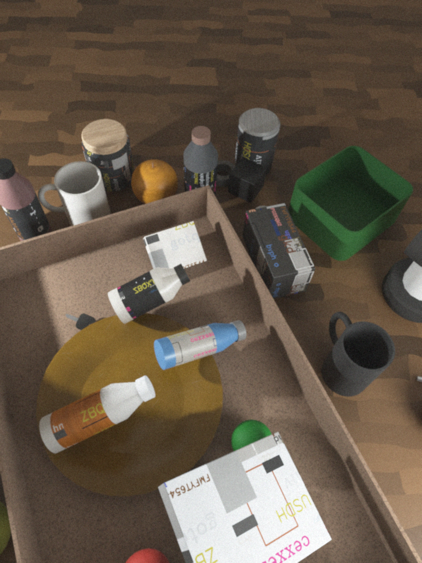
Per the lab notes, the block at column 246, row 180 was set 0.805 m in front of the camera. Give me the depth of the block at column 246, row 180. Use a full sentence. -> The block at column 246, row 180 is at a depth of 0.805 m.
